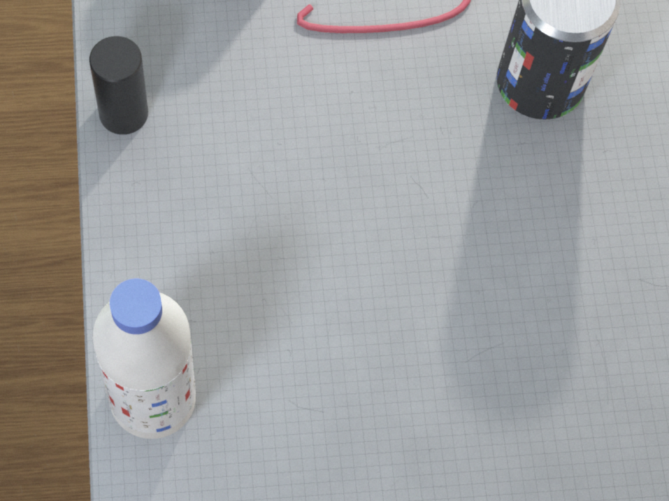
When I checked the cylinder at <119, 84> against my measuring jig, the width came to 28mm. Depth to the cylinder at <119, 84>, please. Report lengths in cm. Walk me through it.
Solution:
Real size = 2.8 cm (from the question)
Opposite edges: (94, 89), (144, 81)
Size in the image = sqrt((144 - 94)^2 + (89 - 81)^2) = 51 px
Focal length ≈ 1560 px
Distance = focal length * real size / size in the image = 1560 * 2.8 / 51 = 85.6 cm
